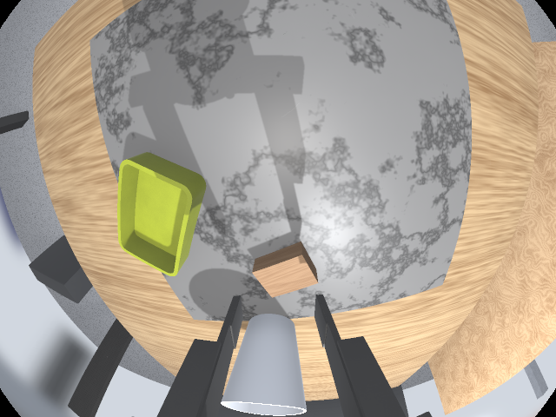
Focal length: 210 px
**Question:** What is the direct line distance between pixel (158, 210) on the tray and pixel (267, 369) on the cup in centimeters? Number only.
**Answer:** 17.9

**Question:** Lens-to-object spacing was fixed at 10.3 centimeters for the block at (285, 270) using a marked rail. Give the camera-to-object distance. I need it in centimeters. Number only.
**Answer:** 10.3

